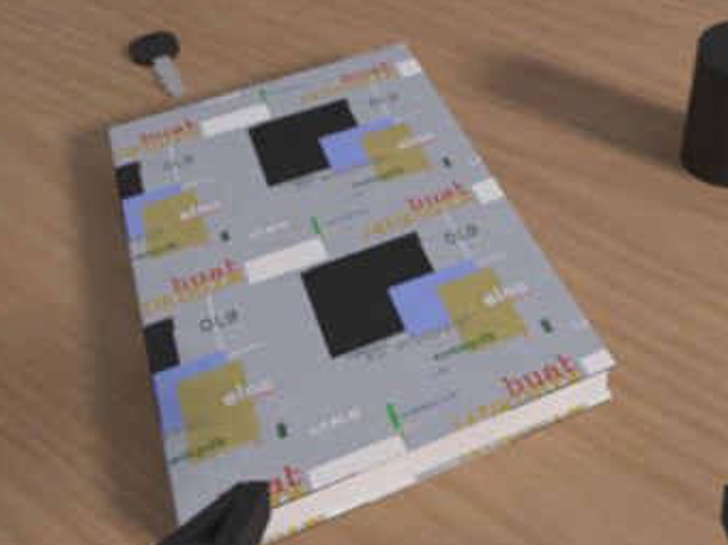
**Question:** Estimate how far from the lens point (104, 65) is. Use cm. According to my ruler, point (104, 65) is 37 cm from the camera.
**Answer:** 37 cm

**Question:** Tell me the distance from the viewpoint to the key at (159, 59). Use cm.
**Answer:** approximately 36.2 cm

